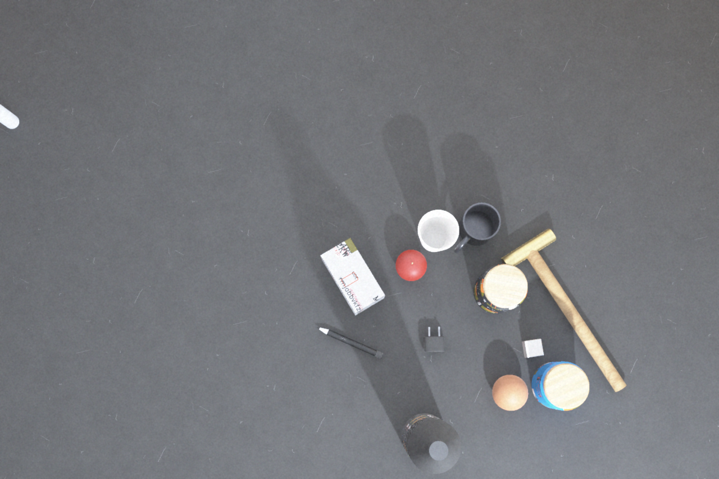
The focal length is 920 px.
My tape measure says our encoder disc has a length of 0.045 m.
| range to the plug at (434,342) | 1.7 m. |
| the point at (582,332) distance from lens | 1.7 m. |
